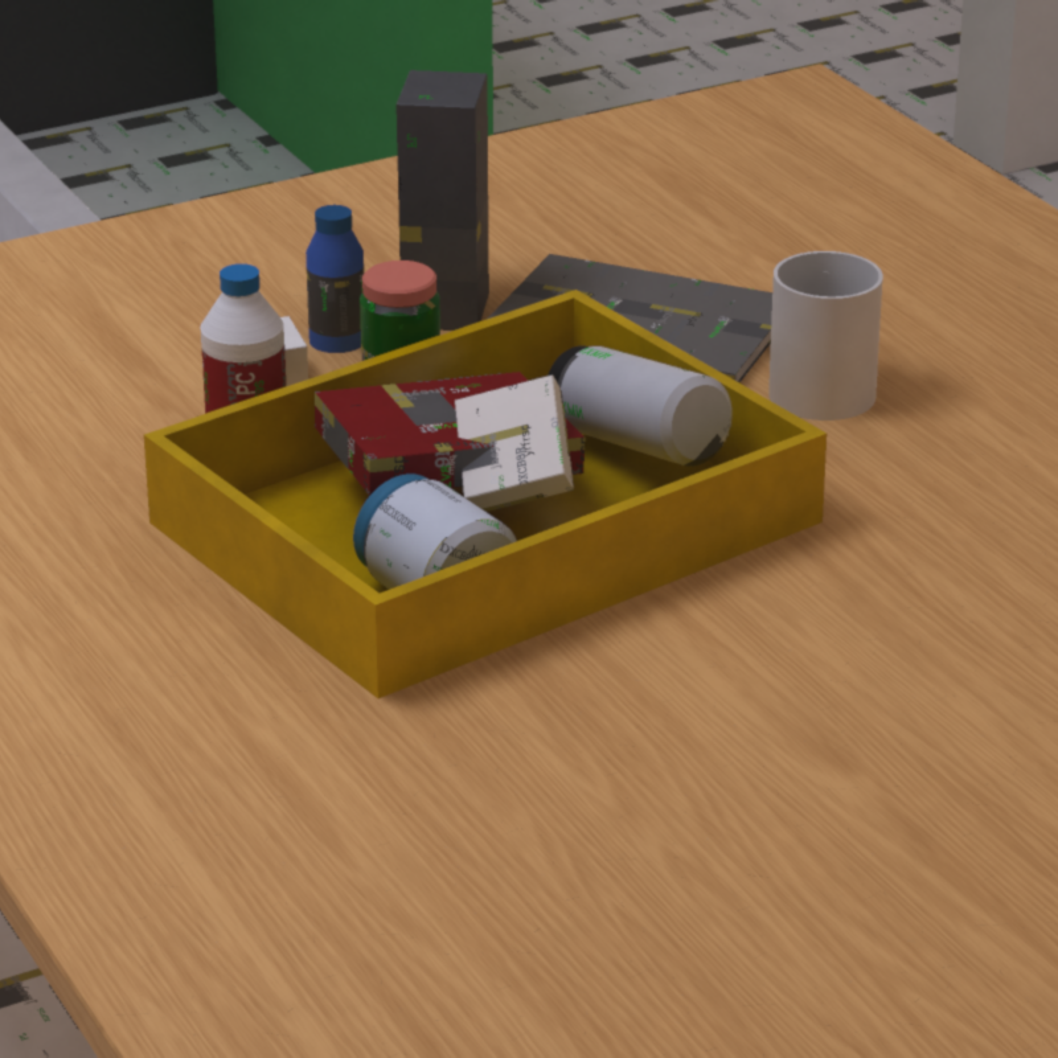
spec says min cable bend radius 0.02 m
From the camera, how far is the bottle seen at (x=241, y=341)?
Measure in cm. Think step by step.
Actual span: about 10.2 cm
Edges: (238, 263), (246, 398)
Span in pixels = sqrt((246 - 238)^2 + (398 - 263)^2) = 135 px
Focal length: about 3310 px
Distance from the camera = focal length * actual span / span in pixels = 3310 * 10.2 / 135 = 250.1 cm
